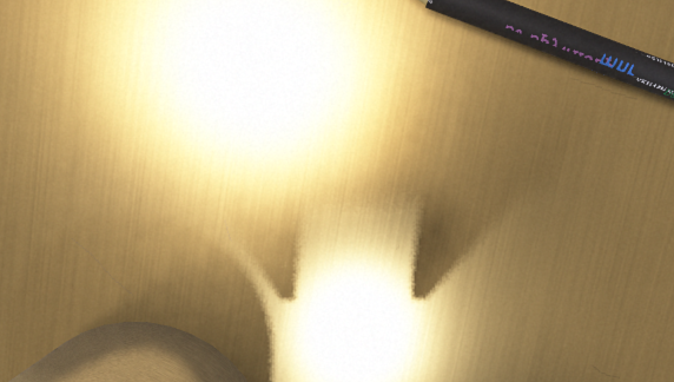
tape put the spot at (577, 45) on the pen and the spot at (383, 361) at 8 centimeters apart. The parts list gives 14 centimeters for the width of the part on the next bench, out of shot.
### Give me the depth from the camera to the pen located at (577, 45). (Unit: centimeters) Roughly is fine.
11 centimeters.

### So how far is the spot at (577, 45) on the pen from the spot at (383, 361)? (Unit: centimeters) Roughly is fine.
8 centimeters.

